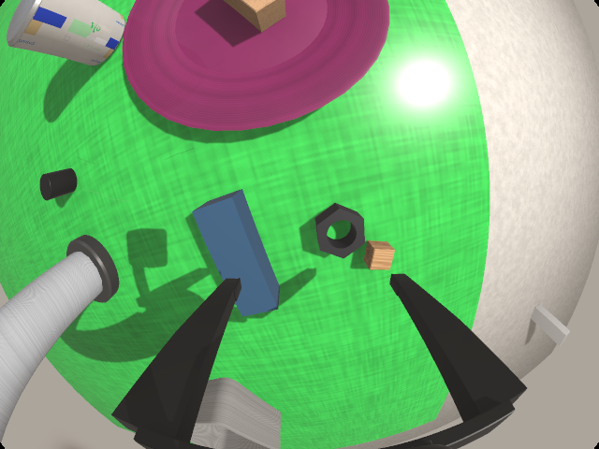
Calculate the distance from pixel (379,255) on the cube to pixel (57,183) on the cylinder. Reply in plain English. Approximately 0.342 m.
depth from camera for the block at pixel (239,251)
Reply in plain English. It's roughly 0.171 m from the lens.
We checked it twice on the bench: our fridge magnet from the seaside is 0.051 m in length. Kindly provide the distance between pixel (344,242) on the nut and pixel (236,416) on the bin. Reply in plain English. approx 0.275 m
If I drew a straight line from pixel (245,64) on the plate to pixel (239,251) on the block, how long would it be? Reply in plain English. Looks like 0.153 m.
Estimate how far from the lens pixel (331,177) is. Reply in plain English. About 0.19 m.
